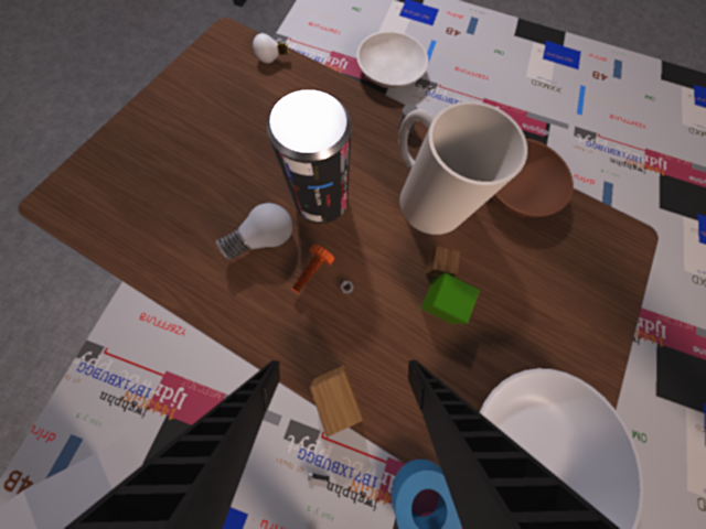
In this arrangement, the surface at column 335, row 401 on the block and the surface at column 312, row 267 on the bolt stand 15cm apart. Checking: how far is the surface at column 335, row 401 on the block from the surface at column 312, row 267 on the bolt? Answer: 15cm
